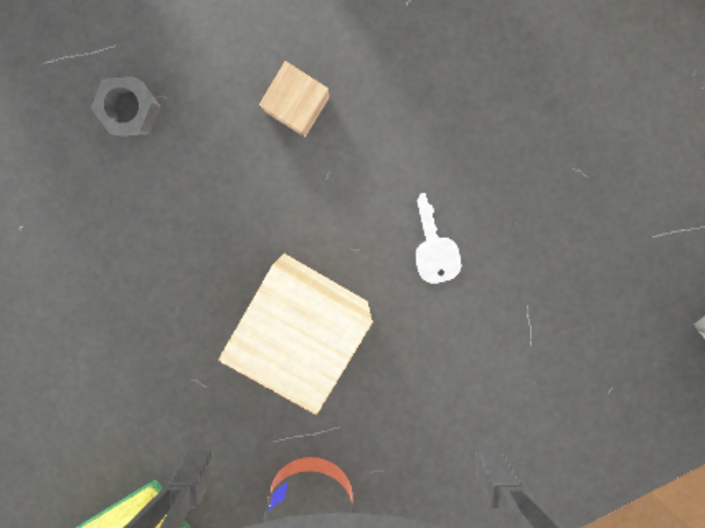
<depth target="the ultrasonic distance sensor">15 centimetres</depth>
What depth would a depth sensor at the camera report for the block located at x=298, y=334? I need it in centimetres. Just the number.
23.9

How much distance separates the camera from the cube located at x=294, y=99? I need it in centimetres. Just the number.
25

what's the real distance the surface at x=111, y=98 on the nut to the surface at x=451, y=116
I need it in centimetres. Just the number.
16.9

